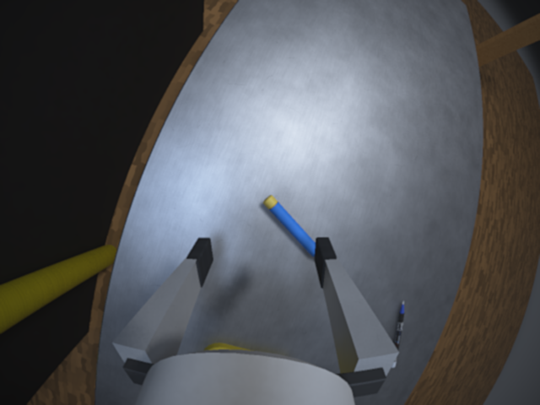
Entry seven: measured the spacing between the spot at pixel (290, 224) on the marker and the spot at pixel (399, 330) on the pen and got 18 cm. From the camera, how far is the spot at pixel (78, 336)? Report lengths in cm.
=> About 58.1 cm
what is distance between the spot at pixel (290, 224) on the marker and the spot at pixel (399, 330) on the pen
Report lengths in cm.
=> 18 cm
